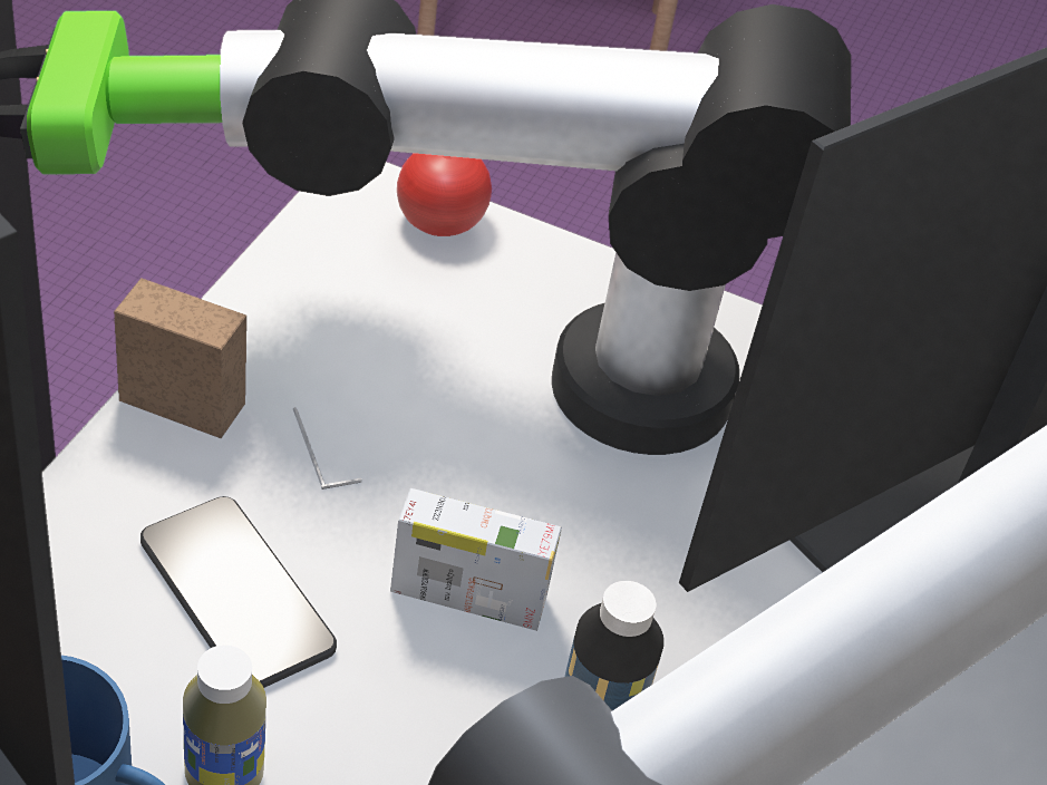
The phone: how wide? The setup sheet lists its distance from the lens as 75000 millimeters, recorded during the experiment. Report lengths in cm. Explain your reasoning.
75000 millimeters can't be right, so I'll go by the picture.
Distance from the camera ≈ 113.9 cm
Edges: (194, 624), (279, 562)
Span in the image = sqrt((279 - 194)^2 + (624 - 562)^2) = 105 px
Focal length ≈ 1810 px
Physical span = distance from the camera * span in the image / focal length = 113.9 * 105 / 1810 = 6.6 cm
